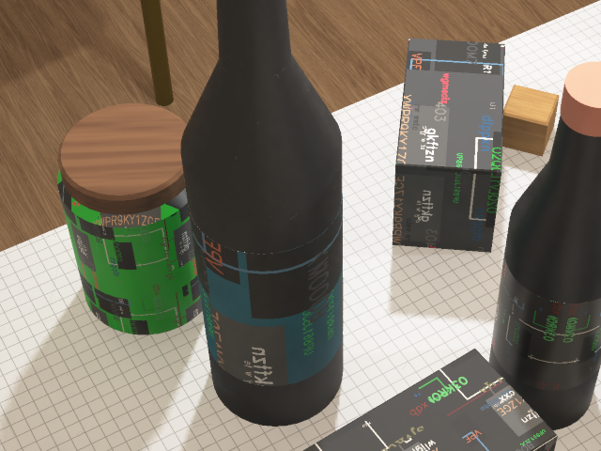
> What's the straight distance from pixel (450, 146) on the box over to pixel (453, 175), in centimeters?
around 1.9 centimetres
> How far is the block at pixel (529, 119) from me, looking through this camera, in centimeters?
around 82.4 centimetres
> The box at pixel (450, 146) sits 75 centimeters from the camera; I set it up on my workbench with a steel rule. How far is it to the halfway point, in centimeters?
37.5 centimetres
